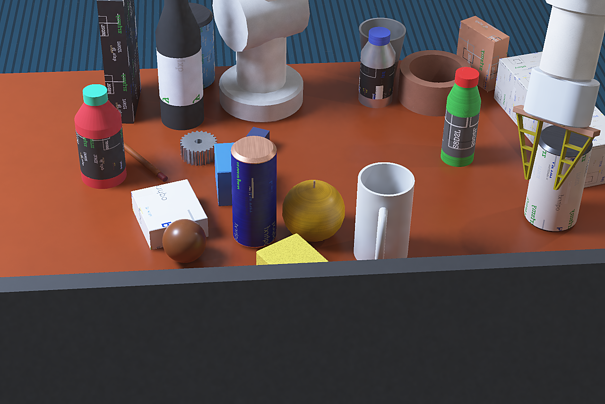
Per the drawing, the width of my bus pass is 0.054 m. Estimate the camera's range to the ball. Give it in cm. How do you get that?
True size ≈ 5.1 cm
Endpoints: (162, 241), (206, 241)
Size in the image = 206 − 162 = 44 px
Focal length ≈ 1150 px
Depth = focal length × true size / size in the image = 1150 × 5.1 / 44 = 133.3 cm
